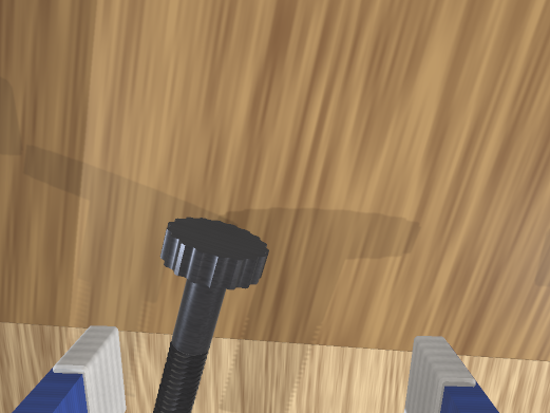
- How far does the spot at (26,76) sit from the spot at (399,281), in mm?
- 172 millimetres.
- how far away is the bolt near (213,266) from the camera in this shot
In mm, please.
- 121 millimetres.
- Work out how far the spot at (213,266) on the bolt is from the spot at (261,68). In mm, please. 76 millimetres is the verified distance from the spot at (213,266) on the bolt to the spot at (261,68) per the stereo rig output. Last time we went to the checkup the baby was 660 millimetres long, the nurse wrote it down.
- 76 millimetres.
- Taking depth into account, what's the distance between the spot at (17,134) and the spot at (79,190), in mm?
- 32 millimetres.
